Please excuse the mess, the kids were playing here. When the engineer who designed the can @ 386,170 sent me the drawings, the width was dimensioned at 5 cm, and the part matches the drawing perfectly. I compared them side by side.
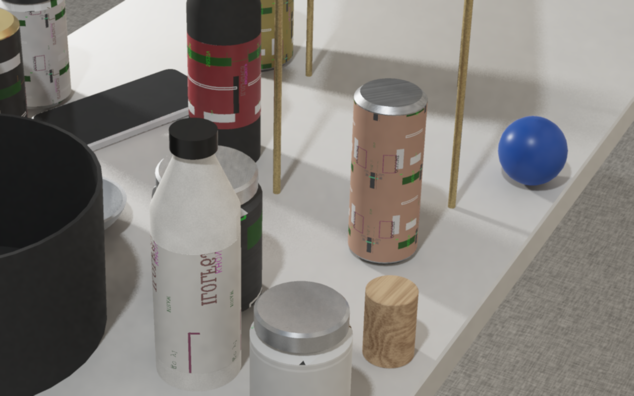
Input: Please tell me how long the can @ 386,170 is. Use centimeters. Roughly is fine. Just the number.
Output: 13
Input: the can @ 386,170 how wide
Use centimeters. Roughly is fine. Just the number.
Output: 5
